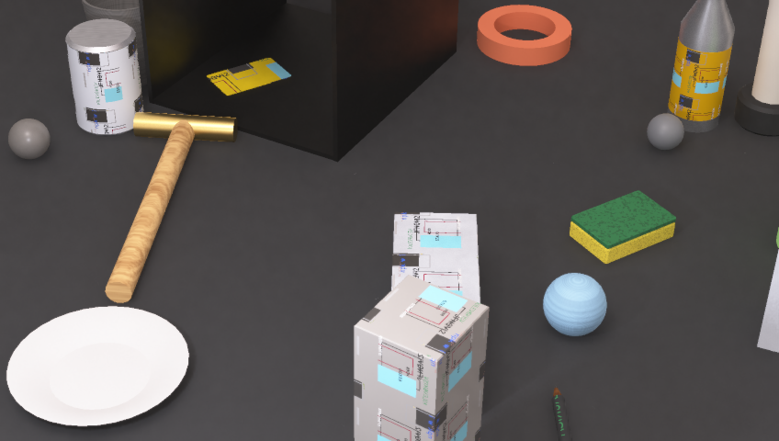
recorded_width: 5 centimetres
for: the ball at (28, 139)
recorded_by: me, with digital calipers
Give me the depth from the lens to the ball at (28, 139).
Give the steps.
Actual size ~ 5.0 cm (your figure)
Edges: (8, 138), (50, 138)
Size in the image = 50 - 8 = 42 px
Focal length ~ 1350 px
Depth = focal length * actual size / size in the image = 1350 * 5.0 / 42 = 160.7 cm
